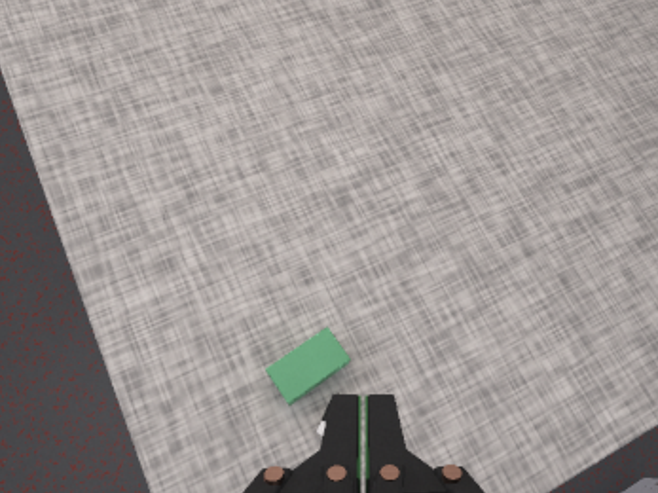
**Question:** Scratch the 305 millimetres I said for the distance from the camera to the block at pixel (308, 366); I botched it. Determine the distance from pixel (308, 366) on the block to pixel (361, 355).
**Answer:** 54 millimetres

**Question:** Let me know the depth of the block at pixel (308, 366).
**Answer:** 402 millimetres

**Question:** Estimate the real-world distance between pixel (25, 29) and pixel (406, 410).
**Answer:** 537 millimetres

